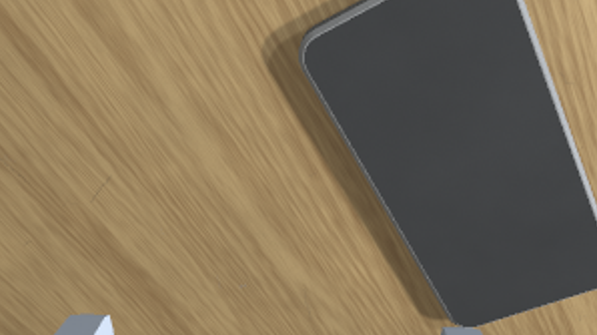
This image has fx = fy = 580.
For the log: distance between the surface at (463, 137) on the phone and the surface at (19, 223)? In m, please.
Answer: 0.182
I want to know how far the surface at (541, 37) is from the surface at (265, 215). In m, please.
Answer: 0.118
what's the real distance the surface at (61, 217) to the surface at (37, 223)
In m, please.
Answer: 0.012
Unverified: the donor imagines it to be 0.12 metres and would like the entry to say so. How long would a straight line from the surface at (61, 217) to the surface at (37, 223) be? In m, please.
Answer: 0.012
